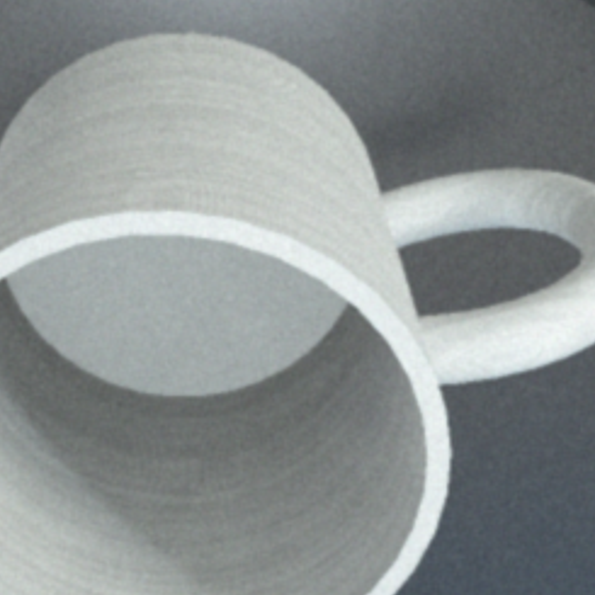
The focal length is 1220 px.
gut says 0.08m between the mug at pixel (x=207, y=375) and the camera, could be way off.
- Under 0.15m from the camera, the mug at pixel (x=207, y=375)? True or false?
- false
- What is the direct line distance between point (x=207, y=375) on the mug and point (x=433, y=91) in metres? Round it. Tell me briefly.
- Roughly 0.07m.
